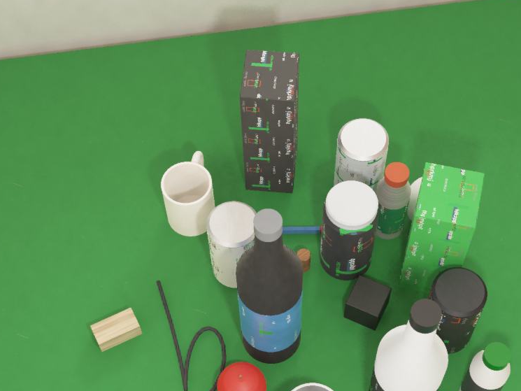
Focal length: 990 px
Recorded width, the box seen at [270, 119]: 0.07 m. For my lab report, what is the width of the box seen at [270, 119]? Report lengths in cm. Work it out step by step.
True size ≈ 7.0 cm (your figure)
So the width is 7.0 cm.
